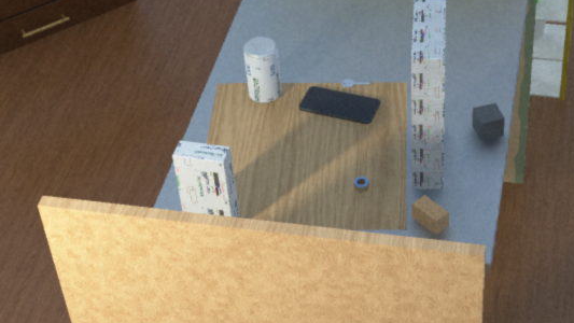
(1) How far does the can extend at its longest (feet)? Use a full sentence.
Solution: The true length of the can, not its pixel size, is 0.4 ft.
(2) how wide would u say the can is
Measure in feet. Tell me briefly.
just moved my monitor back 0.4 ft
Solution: The can has a width of 0.2 ft.
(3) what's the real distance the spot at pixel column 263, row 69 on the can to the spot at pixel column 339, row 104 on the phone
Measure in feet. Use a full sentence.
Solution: In the real scene, the spot at pixel column 263, row 69 on the can and the spot at pixel column 339, row 104 on the phone are separated by 0.5 ft, point to point.
